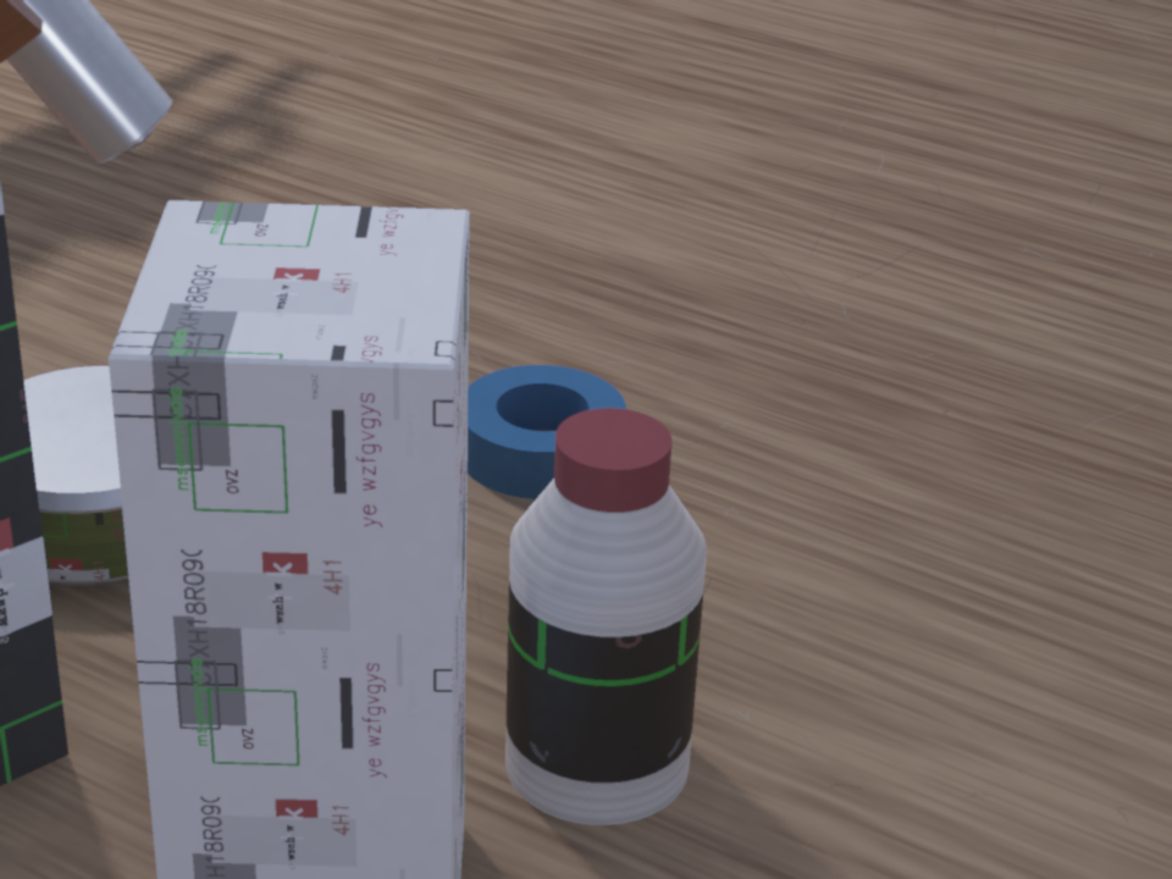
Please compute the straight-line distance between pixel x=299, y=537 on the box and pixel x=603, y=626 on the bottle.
125 millimeters.
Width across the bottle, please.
51 millimeters.
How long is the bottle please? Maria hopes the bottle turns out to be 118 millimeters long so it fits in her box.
116 millimeters.
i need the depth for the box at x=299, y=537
441 millimeters.
